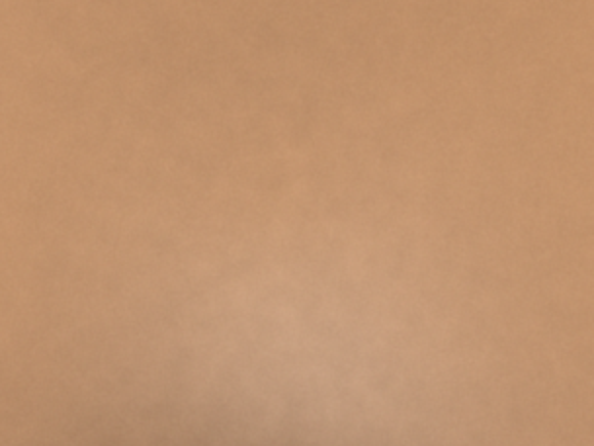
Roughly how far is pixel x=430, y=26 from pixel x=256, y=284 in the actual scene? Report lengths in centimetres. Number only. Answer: 5.1
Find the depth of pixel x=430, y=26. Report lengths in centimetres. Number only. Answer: 13.1
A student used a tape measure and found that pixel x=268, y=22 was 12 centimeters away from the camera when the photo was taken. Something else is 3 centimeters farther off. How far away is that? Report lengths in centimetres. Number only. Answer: 15
